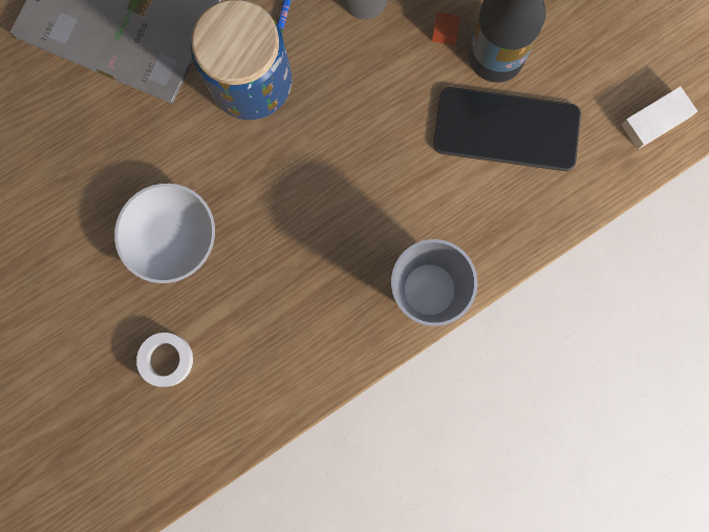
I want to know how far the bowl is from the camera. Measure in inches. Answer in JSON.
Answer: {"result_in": 43.1}
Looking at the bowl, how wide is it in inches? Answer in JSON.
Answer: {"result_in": 3.9}
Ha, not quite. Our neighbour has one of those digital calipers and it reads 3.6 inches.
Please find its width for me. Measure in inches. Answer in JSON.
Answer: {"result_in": 3.6}
